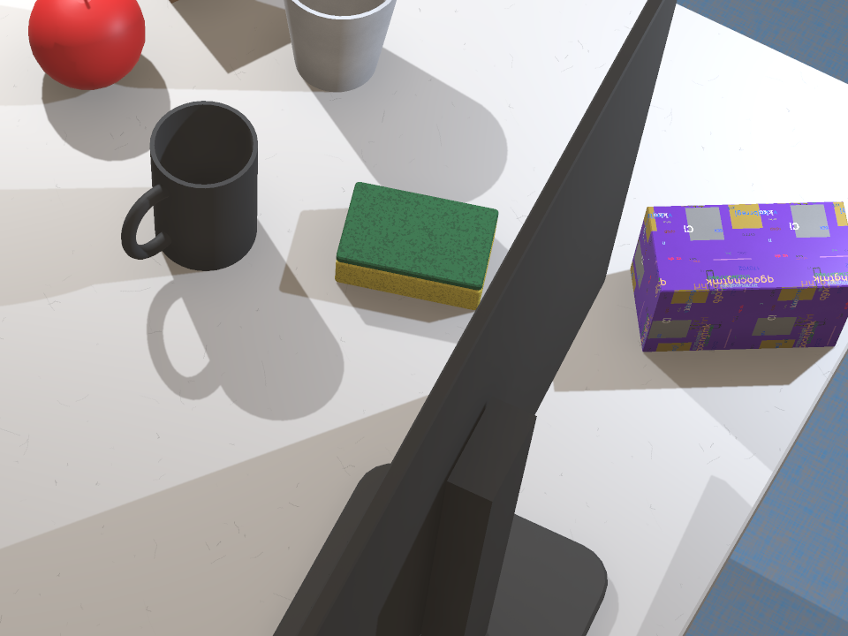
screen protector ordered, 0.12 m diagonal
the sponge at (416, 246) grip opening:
0.07 m
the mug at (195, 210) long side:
0.12 m
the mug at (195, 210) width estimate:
0.07 m
